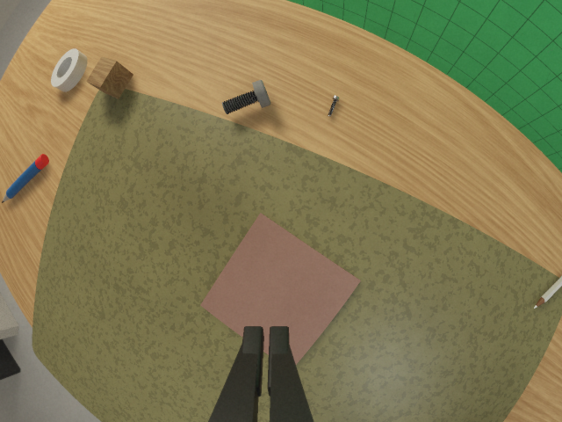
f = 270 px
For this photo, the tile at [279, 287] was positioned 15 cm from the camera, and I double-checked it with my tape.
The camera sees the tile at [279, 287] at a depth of 15 cm.
